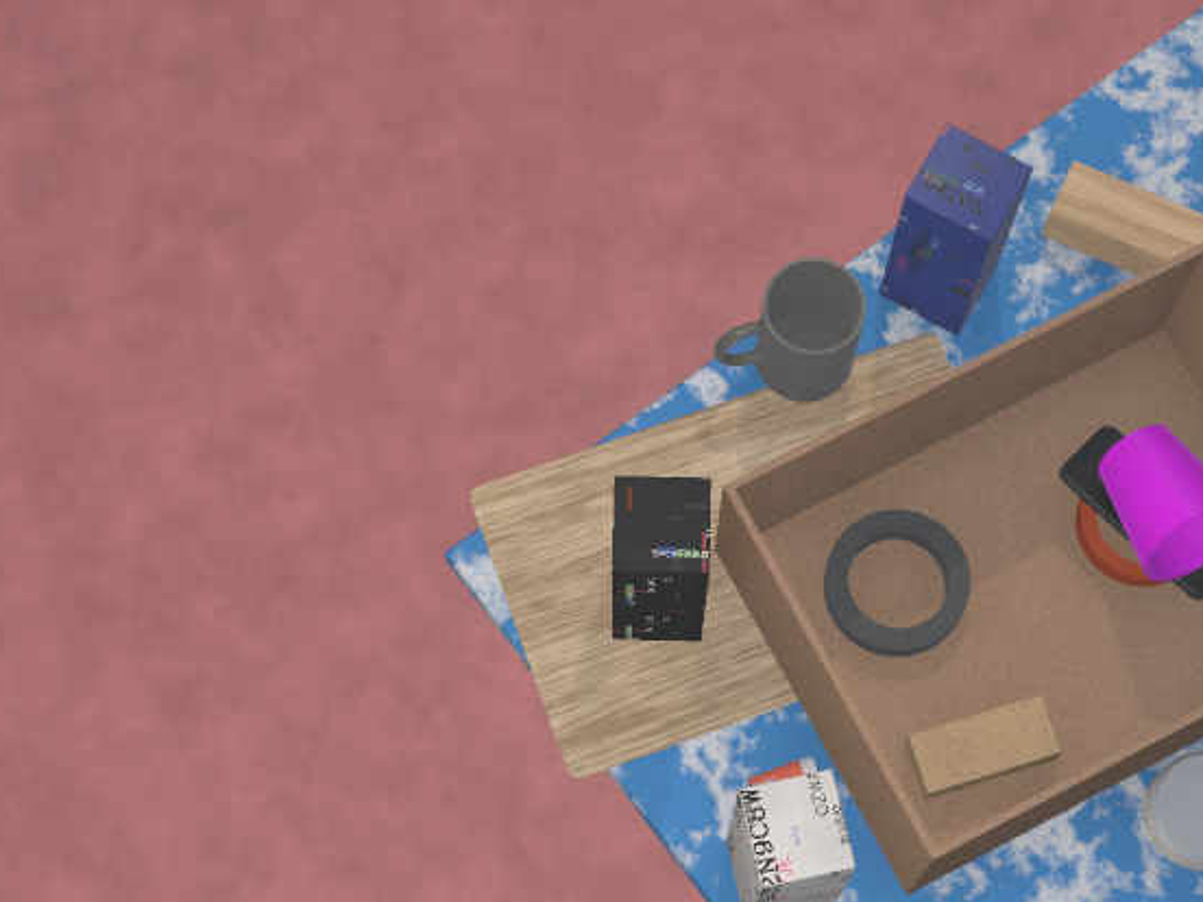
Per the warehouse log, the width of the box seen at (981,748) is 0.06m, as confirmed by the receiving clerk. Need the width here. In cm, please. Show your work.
True size = 6.0 cm (from the question)
No estimate is needed, so the answer is 6.0 cm.
